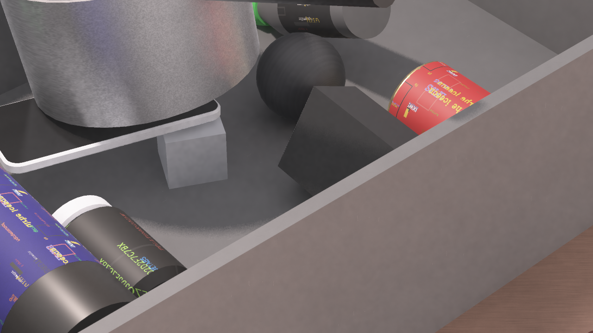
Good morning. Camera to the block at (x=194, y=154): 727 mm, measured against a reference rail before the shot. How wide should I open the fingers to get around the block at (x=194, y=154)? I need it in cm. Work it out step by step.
Distance = 72.7 cm (as stated)
Endpoints: (162, 165), (226, 146)
Apparent size = sqrt((226 - 162)**2 + (165 - 146)**2) = 67 px
Focal length ~ 1390 px
Physical size = distance * apparent size / focal length = 72.7 * 67 / 1390 = 3.5 cm
